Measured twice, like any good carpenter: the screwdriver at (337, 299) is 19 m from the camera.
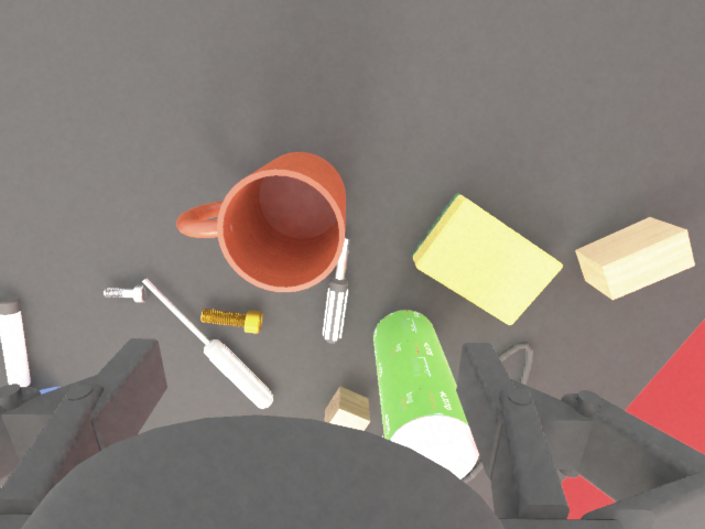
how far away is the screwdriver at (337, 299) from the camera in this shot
It looks closer to 0.319 m, so I'd double-check that 19 m.
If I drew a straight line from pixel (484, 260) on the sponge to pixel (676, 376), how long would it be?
Somewhere around 0.539 m.
